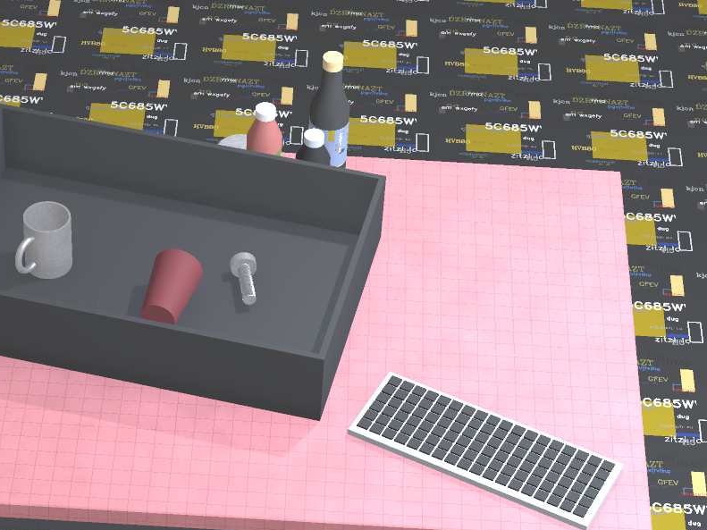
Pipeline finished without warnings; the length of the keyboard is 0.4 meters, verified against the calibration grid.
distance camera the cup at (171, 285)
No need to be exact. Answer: approx. 3.8 meters
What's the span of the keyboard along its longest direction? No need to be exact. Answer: 0.4 meters
